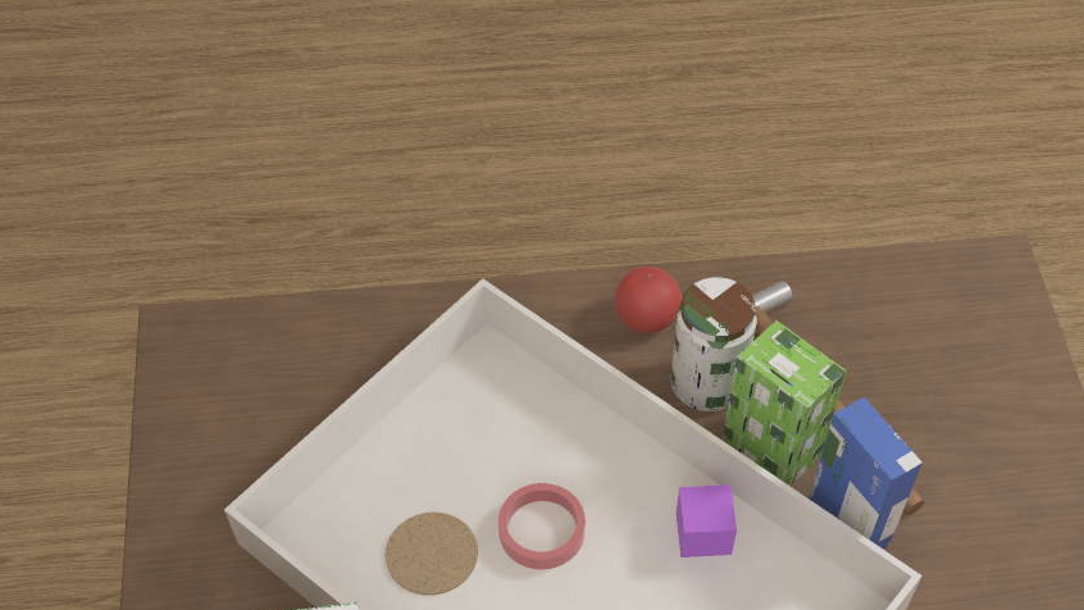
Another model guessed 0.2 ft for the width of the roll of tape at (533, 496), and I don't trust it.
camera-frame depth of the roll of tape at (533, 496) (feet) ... 5.1
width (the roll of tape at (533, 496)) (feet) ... 0.3
